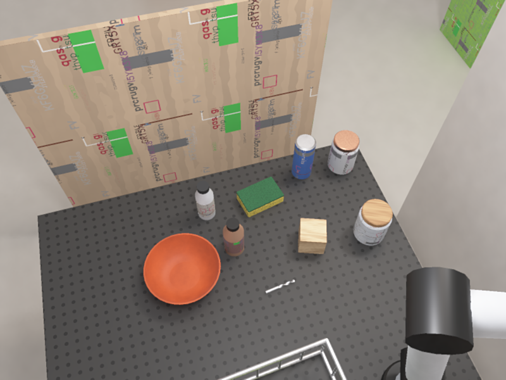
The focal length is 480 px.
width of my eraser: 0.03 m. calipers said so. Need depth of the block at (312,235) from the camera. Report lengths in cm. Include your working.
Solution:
Actual span ~ 6.4 cm
Edges: (298, 235), (325, 236)
Apparent span = sqrt((325 - 298)**2 + (236 - 235)**2) = 27 px
Distance = focal length * actual span / apparent span = 480 * 6.4 / 27 = 113.8 cm
